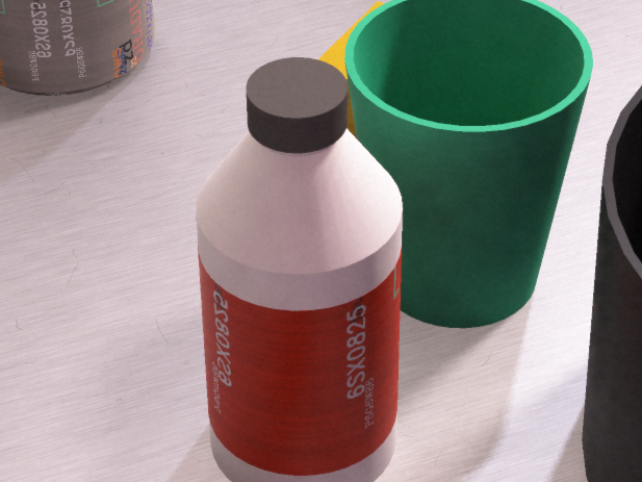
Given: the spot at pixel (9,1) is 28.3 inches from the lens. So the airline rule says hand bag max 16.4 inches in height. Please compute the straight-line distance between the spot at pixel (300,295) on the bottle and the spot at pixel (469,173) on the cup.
3.4 inches
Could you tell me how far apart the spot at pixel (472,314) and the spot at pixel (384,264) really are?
4.2 inches
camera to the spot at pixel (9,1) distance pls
28.3 inches
